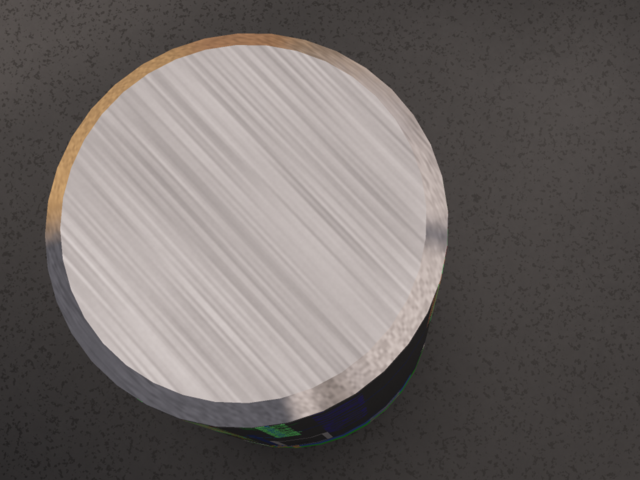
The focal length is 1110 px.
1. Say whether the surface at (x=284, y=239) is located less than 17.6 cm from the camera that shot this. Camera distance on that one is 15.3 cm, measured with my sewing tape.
Yes
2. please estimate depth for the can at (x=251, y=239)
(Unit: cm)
The can at (x=251, y=239) sits 15.3 cm from the camera.
